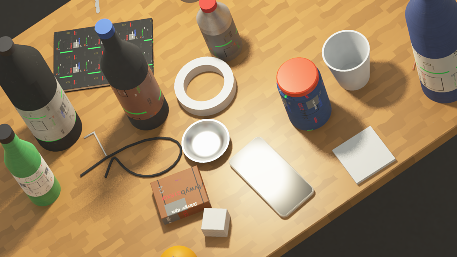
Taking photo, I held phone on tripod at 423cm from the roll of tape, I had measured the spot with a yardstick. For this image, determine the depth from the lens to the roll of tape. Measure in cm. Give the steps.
Distance = 423.0 cm, as given
No estimate is needed, so the answer is 423.0 cm.
